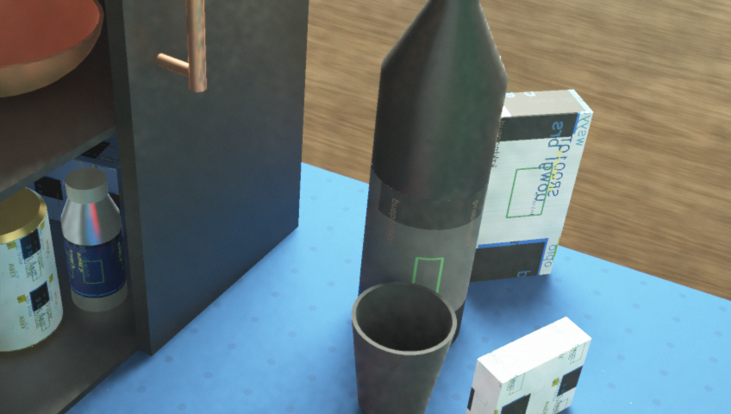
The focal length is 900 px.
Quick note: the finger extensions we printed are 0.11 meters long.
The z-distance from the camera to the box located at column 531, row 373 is 0.62 meters.
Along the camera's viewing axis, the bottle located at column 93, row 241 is 0.68 meters out.
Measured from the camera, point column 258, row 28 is 0.66 meters away.
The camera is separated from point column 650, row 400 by 0.7 meters.
